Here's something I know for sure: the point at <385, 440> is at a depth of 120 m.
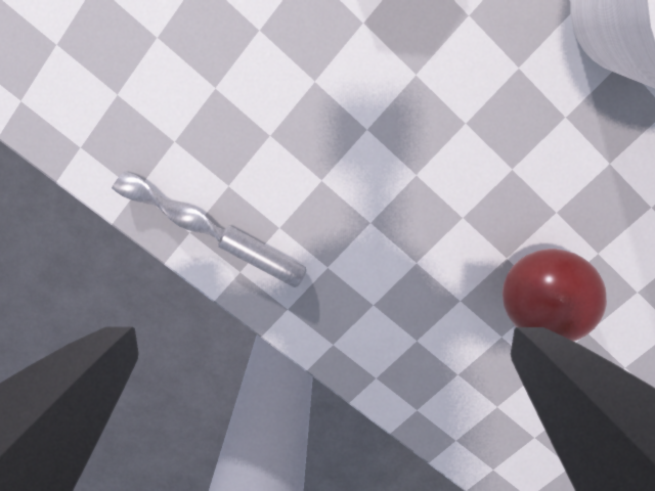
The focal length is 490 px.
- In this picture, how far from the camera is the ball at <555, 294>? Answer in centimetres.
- 20.1 centimeters.
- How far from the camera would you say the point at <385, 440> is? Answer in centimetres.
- Roughly 123.2 centimeters. The 120 m figure must have the wrong number or unit.
